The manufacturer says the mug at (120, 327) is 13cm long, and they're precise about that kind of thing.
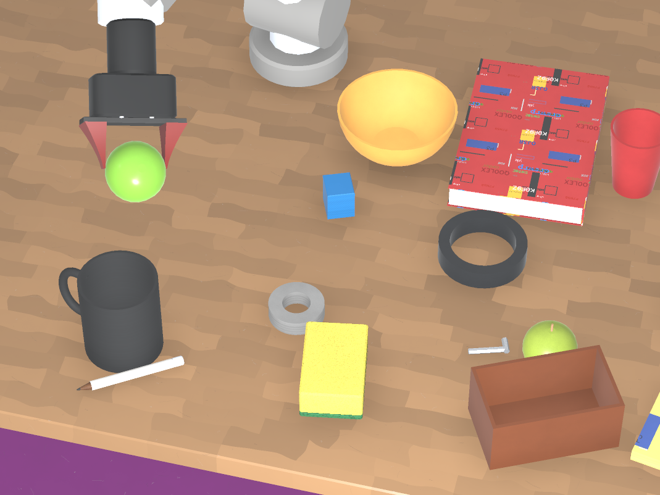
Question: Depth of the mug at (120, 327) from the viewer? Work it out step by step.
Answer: True size = 13.0 cm (your figure)
Edge pixels: (97, 255), (143, 365)
Apparent size = √((143 - 97)² + (365 - 255)²) = 119 px
Focal length ≈ 2160 px
Distance = focal length × true size / apparent size = 2160 × 13.0 / 119 = 236.0 cm
